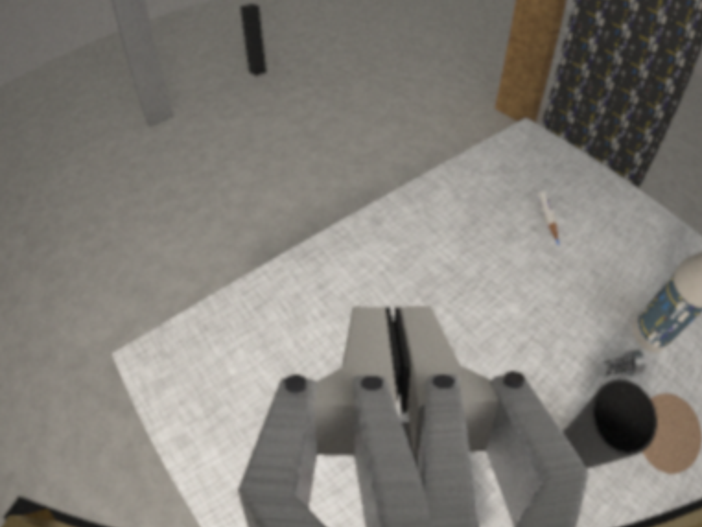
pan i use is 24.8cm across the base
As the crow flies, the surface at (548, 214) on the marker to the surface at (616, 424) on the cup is 33.2cm.
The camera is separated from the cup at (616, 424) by 35cm.
